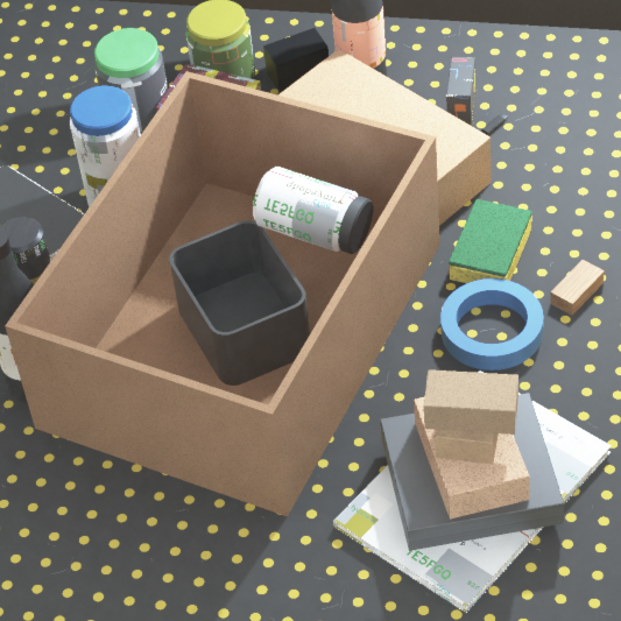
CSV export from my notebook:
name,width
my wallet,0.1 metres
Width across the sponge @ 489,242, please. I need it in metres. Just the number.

0.07

